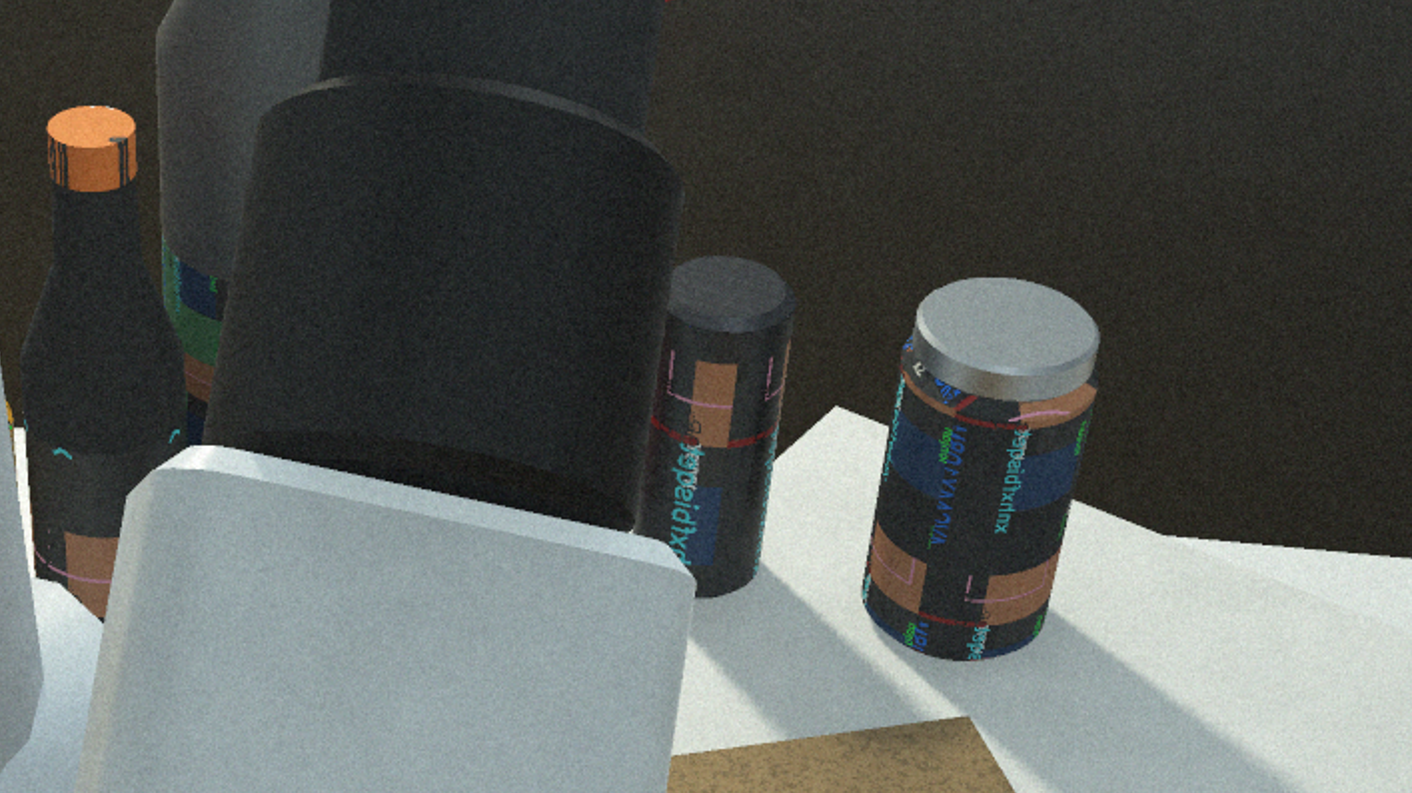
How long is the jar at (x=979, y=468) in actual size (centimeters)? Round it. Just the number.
15

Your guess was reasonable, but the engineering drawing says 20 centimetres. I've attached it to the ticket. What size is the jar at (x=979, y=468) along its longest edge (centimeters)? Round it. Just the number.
20

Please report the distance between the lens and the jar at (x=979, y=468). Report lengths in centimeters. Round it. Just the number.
136

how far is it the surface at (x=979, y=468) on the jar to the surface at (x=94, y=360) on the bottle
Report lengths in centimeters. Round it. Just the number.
44

